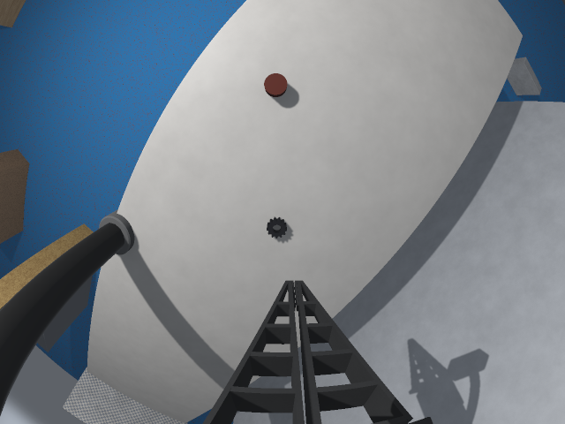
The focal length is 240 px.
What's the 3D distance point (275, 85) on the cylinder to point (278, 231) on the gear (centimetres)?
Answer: roughly 24.9 centimetres
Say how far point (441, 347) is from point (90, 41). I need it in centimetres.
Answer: roughly 222.4 centimetres
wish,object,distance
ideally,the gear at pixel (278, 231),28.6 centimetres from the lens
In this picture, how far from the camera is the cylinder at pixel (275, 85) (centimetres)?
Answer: roughly 32.9 centimetres
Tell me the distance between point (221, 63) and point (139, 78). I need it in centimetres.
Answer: roughly 107.3 centimetres
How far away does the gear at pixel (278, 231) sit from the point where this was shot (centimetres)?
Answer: roughly 42.1 centimetres
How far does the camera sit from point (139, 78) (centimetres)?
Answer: roughly 99.4 centimetres
